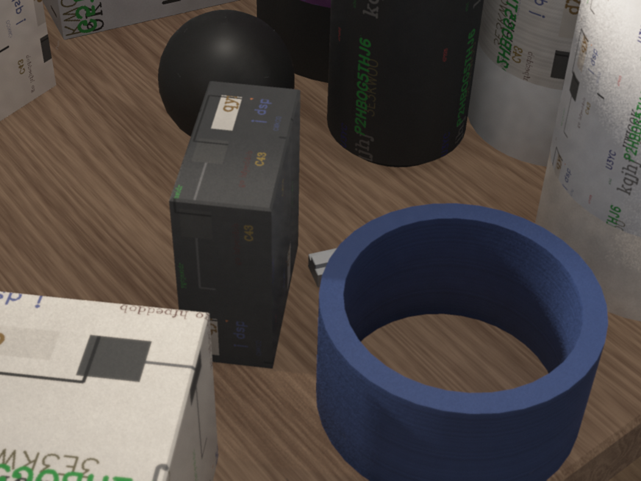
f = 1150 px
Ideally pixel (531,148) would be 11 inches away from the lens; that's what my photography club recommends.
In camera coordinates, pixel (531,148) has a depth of 19 inches.
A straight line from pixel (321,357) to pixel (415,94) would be 5 inches long.
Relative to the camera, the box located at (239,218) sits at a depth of 14 inches.
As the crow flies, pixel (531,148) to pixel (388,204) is 3 inches.
